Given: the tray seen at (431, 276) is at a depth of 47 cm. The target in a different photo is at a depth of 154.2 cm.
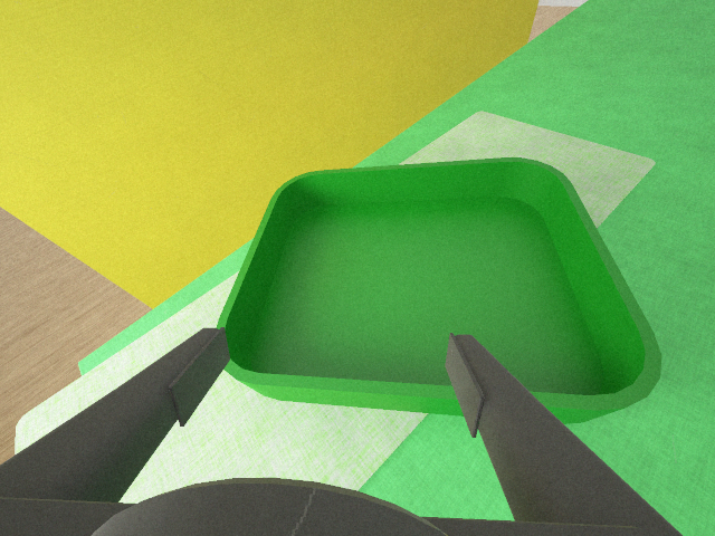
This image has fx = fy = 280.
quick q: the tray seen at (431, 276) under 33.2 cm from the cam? No.
